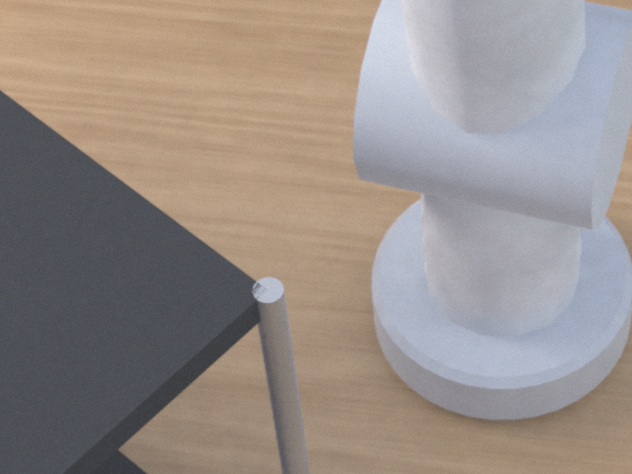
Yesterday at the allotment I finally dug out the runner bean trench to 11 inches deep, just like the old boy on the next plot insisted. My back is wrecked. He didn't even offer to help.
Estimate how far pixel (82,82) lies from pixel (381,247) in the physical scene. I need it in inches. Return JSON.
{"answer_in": 8.4}
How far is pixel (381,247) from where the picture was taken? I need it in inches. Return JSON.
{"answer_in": 41.9}
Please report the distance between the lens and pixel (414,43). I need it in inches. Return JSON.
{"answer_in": 34.5}
